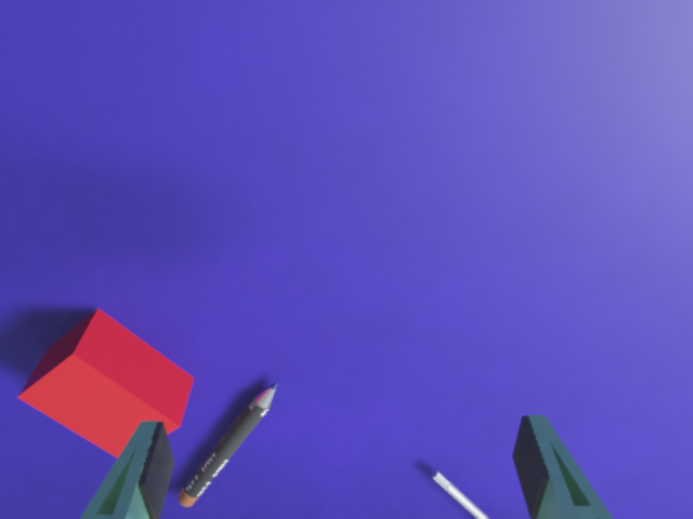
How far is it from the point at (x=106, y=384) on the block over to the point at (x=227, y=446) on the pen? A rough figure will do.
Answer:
6 cm.
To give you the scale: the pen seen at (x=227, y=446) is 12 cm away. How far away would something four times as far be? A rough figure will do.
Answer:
48 cm.
